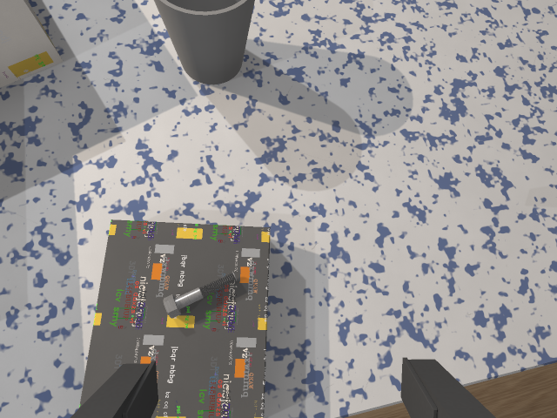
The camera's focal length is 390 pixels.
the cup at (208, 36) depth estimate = 28.4 centimeters
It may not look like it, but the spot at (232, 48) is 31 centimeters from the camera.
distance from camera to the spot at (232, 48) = 31 centimeters
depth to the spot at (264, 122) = 34.6 centimeters
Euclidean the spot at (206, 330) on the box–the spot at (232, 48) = 21.6 centimeters
